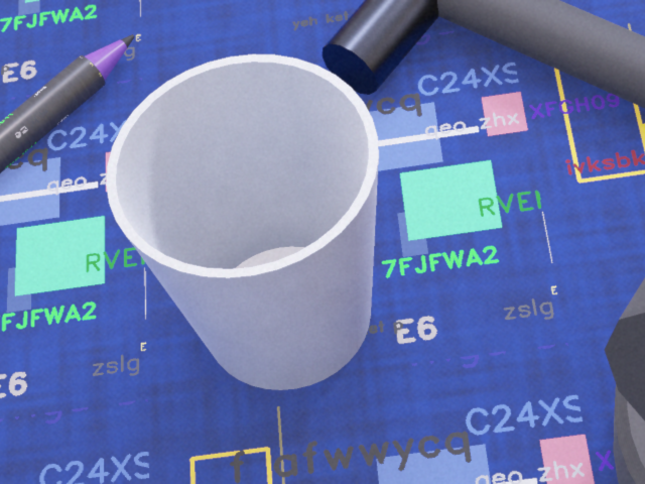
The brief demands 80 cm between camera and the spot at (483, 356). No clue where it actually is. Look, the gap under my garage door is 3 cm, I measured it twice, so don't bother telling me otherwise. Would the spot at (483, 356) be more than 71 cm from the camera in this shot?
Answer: no
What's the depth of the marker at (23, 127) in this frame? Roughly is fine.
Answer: 65 cm
